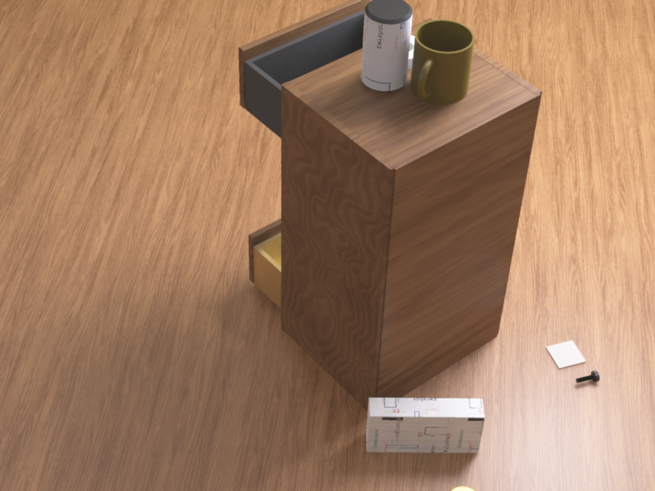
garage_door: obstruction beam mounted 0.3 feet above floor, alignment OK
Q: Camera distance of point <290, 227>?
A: 6.4 feet.
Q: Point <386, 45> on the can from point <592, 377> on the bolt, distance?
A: 2.3 feet.
